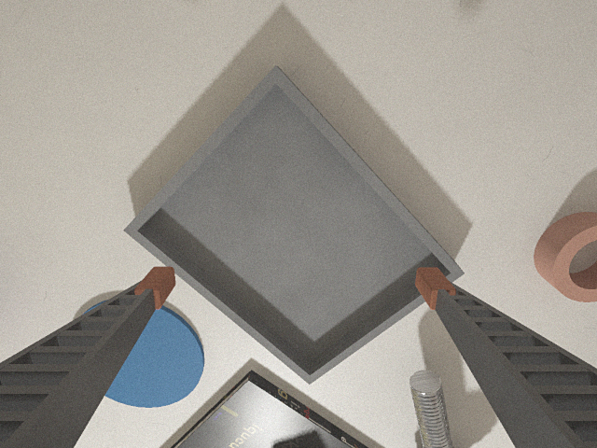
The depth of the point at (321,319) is 243 mm.
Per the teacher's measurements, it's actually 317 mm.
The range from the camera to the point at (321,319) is 317 mm.
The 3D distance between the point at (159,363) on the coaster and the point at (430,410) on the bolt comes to 241 mm.
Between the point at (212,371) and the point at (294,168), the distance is 212 mm.
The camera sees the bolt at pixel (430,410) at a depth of 301 mm.
